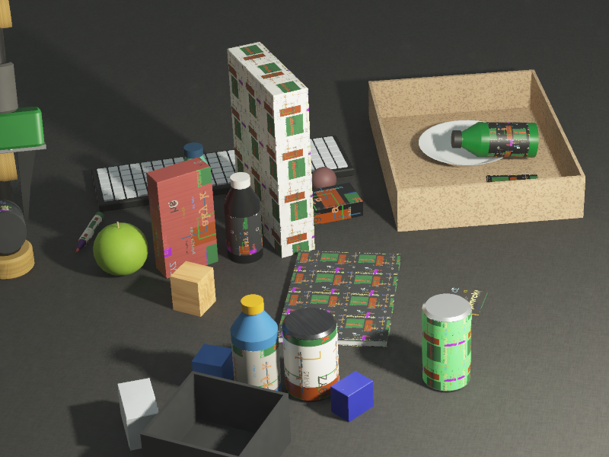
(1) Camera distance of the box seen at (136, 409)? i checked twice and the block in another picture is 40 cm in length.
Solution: 207 cm.
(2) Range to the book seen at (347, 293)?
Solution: 235 cm.
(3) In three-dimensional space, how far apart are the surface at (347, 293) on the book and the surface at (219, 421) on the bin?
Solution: 34 cm.
